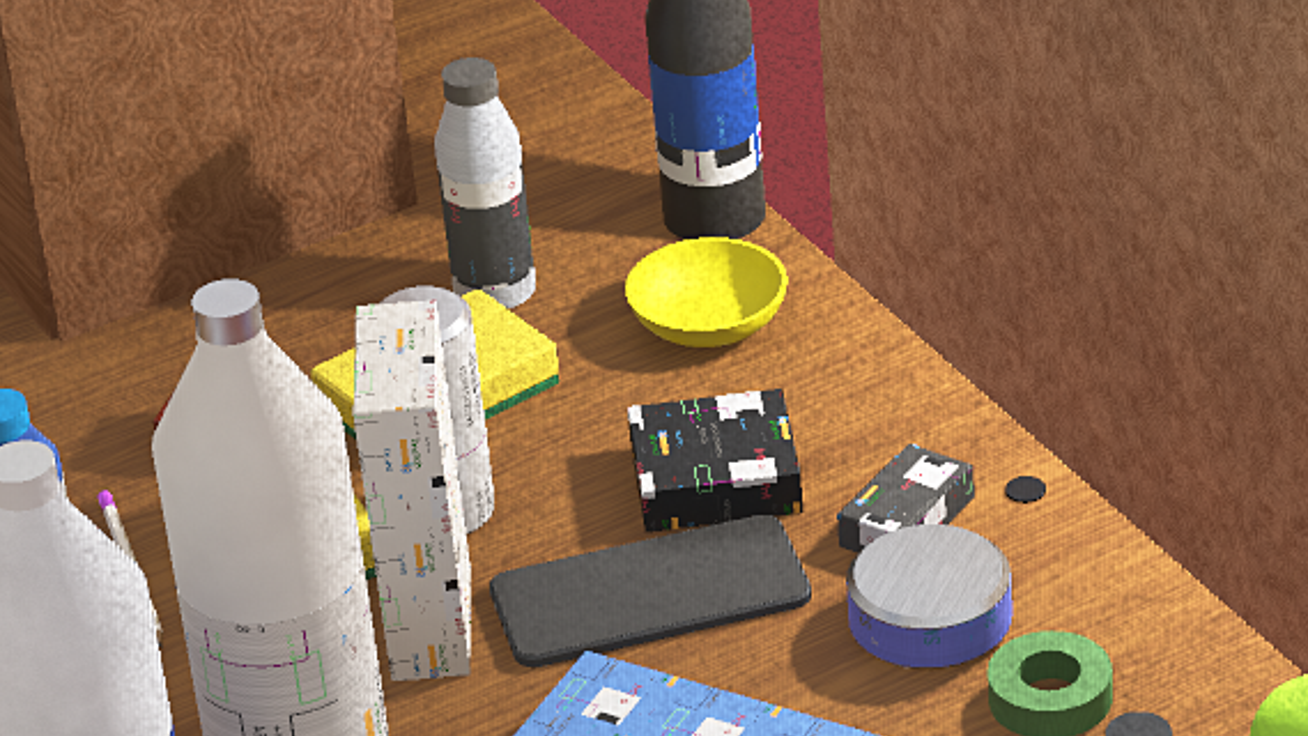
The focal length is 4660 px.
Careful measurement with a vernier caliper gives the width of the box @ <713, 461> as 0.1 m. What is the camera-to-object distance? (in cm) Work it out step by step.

Physical size = 10.0 cm (as stated)
Endpoints: (636, 469), (793, 450)
Apparent size = sqrt((793 - 636)^2 + (469 - 450)^2) = 158 px
Distance from the camera = focal length * physical size / apparent size = 4660 * 10.0 / 158 = 294.9 cm
